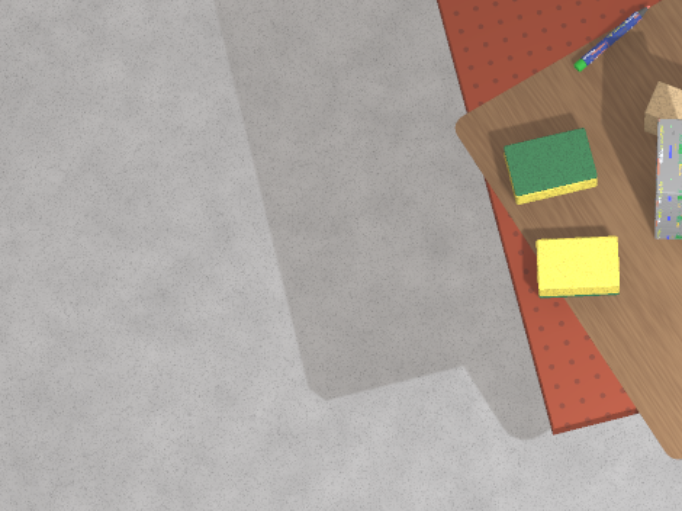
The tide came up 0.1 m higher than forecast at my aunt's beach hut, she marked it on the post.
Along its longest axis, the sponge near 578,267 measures 0.1 m.
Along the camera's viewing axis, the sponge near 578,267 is 4.2 m out.
